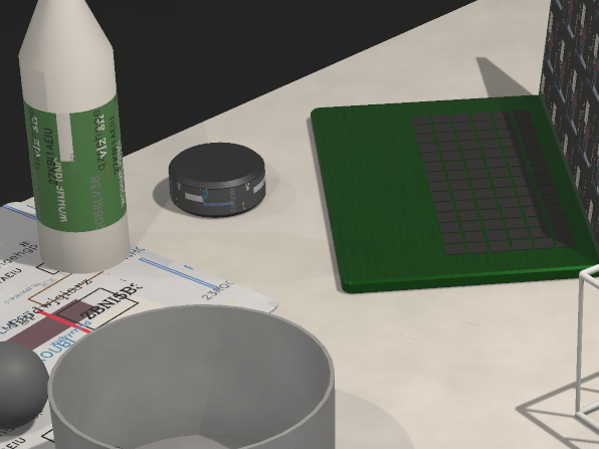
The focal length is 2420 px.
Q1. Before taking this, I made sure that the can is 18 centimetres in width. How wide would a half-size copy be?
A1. 9 centimetres

